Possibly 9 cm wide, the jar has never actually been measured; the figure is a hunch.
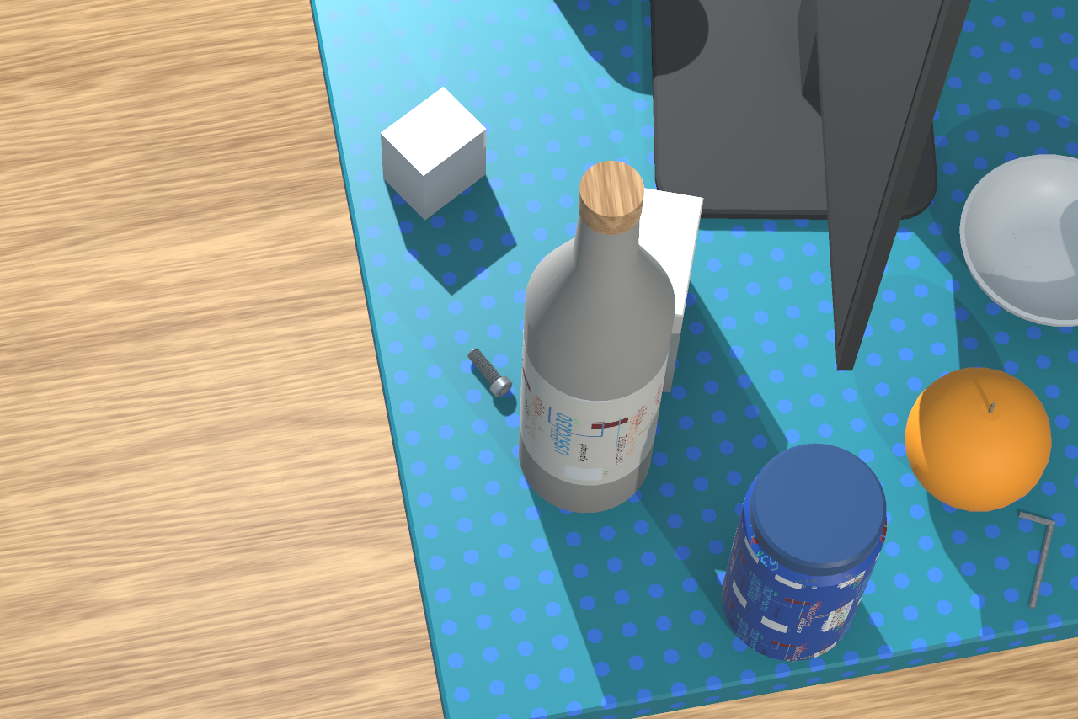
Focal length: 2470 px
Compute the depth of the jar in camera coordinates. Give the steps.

Actual span ≈ 7.2 cm
Endpoints: (738, 525), (868, 578)
Span in the image = √((868 − 738)² + (578 − 525)²) = 140 px
Distance from the camera = focal length × actual span / span in the image = 2470 × 7.2 / 140 = 127.0 cm
